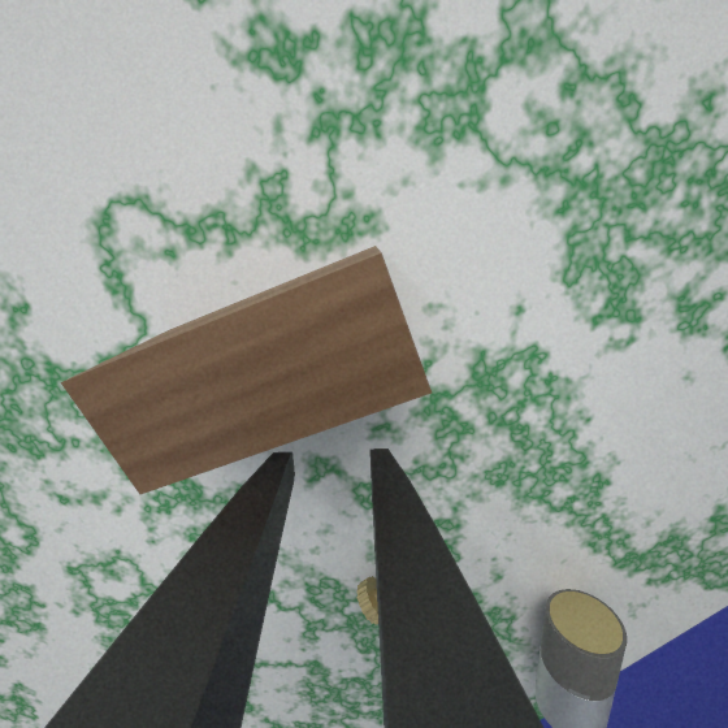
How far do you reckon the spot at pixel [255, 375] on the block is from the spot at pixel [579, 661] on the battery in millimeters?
190 mm
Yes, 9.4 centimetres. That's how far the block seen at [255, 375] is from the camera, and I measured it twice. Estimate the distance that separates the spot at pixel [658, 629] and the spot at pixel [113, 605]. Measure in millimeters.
290 mm
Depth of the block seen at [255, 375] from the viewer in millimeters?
94 mm
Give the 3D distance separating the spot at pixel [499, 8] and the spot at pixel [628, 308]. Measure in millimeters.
110 mm
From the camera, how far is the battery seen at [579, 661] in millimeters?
164 mm
